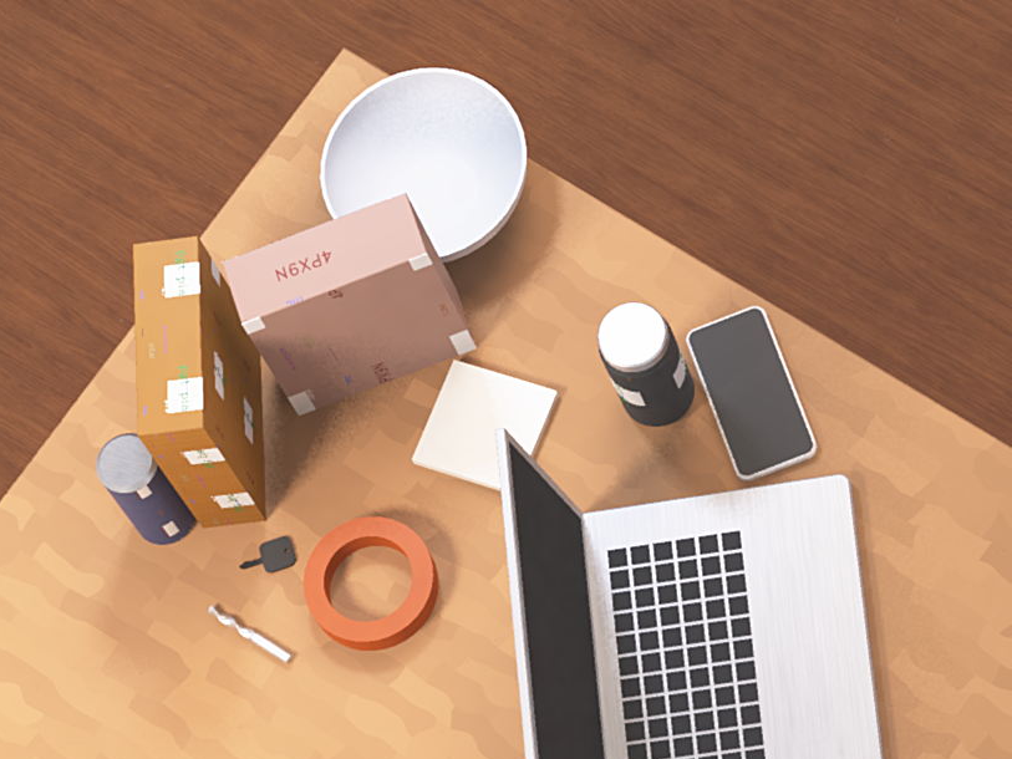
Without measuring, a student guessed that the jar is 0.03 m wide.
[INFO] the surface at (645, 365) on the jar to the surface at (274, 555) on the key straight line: 0.37 m.
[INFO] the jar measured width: 0.06 m.
